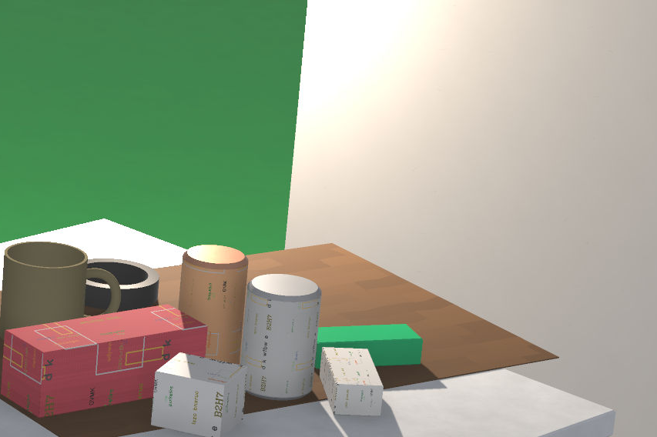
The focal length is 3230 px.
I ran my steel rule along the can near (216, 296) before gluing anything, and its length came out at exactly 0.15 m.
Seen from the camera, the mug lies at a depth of 4.32 m.
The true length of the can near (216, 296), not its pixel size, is 0.15 m.
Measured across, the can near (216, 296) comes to 0.09 m.
